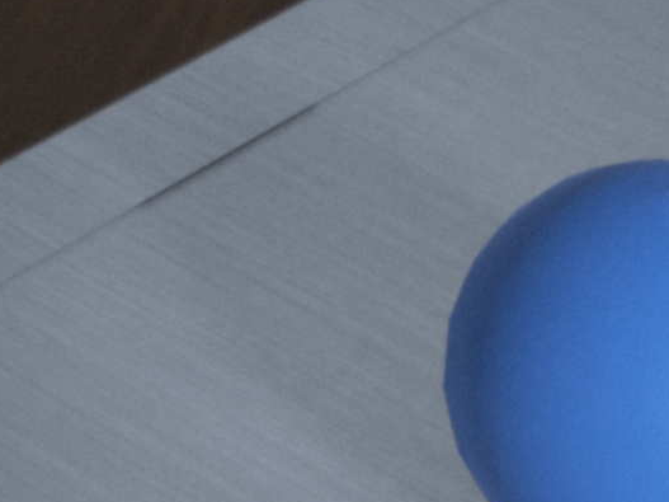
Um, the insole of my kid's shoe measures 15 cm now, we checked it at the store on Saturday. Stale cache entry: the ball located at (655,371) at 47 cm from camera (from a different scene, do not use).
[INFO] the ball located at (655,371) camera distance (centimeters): 31
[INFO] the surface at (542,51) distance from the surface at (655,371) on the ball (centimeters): 12
